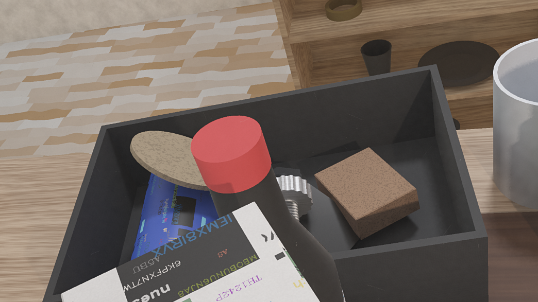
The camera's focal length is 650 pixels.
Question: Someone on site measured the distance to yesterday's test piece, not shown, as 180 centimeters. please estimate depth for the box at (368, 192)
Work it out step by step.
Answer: Actual size ≈ 5.6 cm
Edges: (338, 207), (399, 174)
Apparent size = √((399 − 338)² + (207 − 174)²) = 69 px
Distance from the camera = focal length × actual size ÷ apparent size = 650 × 5.6 ÷ 69 = 52.8 cm
